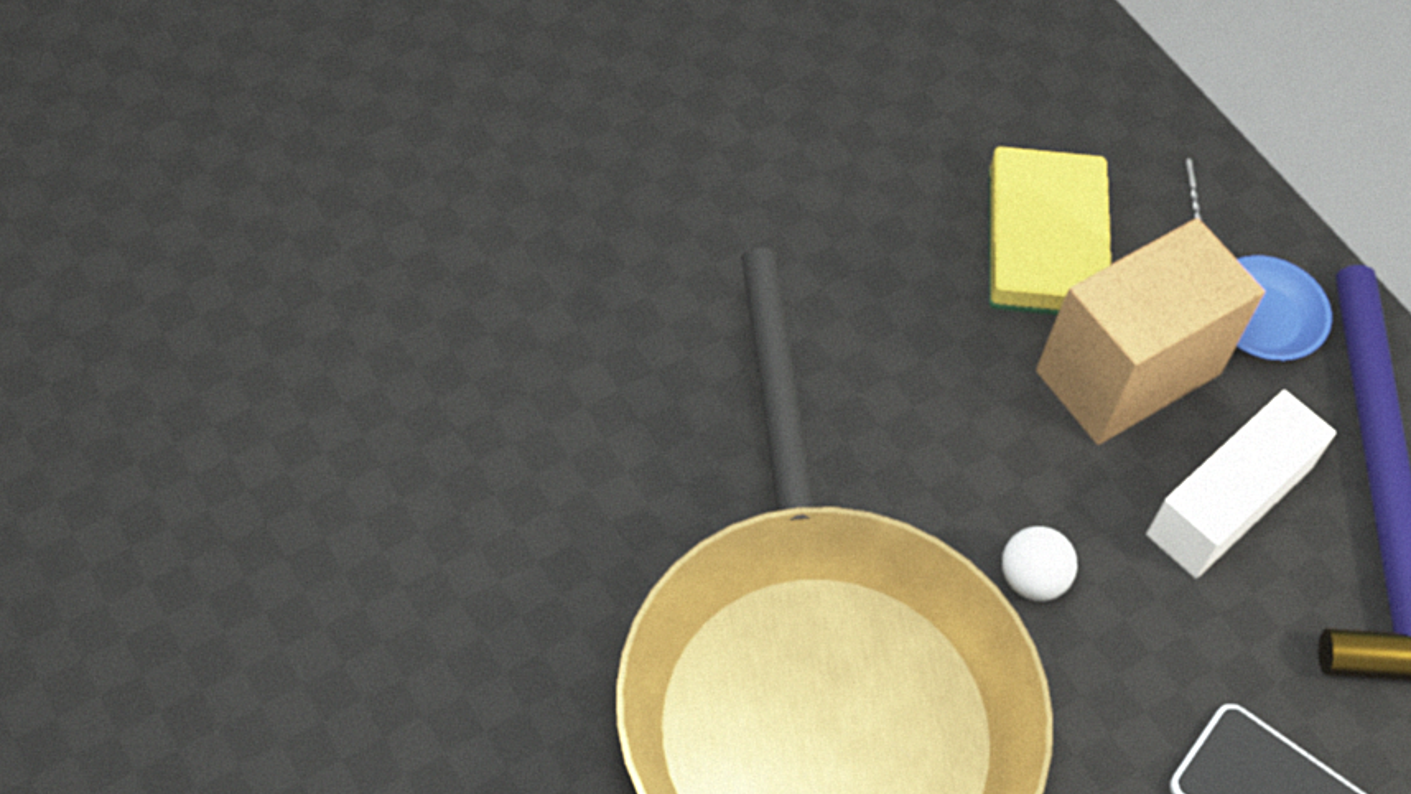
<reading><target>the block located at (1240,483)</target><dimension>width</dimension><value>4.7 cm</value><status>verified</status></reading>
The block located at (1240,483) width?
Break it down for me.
True size = 4.7 cm (given)
There's nothing to calculate: the width is 4.7 cm.
